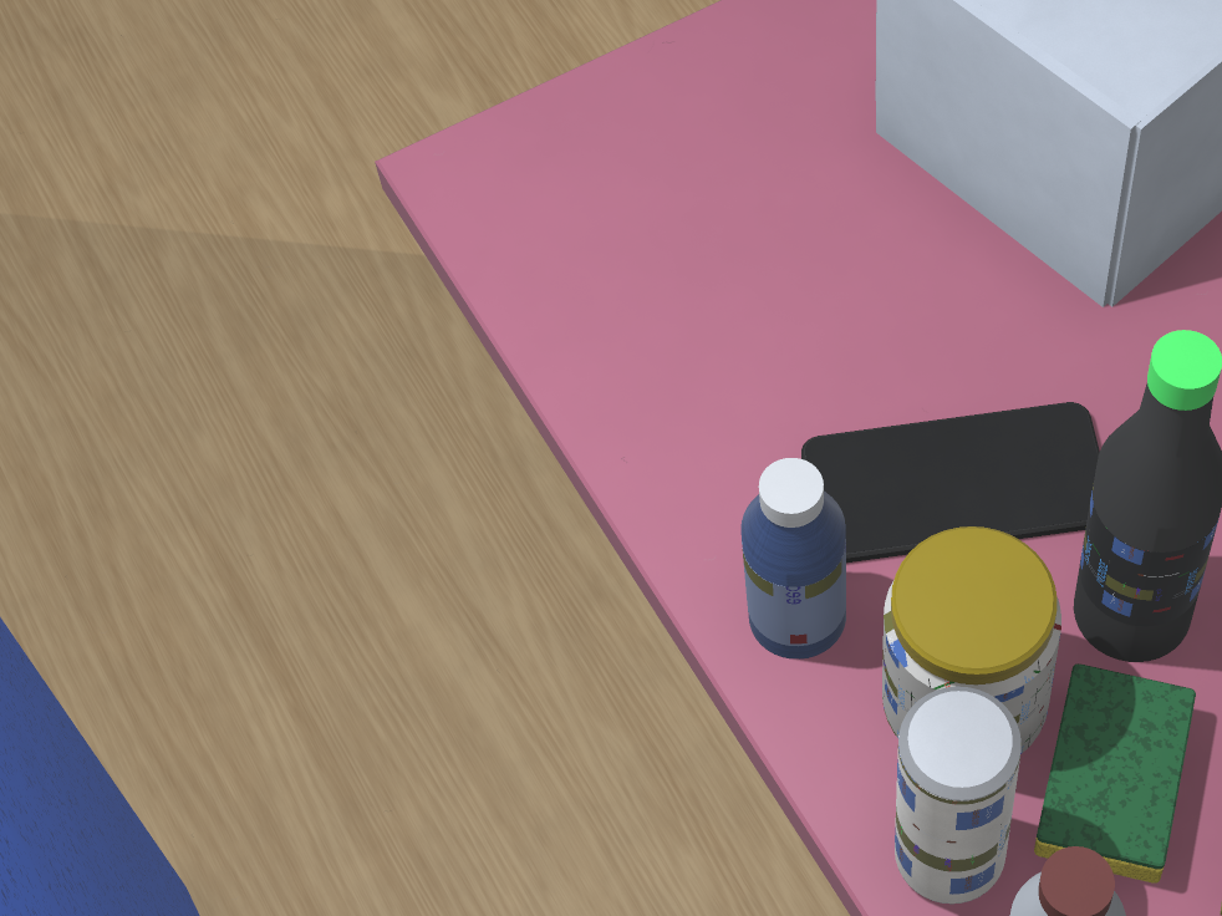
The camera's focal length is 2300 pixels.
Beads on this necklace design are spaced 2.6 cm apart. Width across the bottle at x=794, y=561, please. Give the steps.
Depth ≈ 109.0 cm
Endpoints: (743, 558), (845, 558)
Size in pixels = 845 - 743 = 102 px
True size = depth · size in pixels / focal length = 109.0 · 102 / 2300 = 4.8 cm
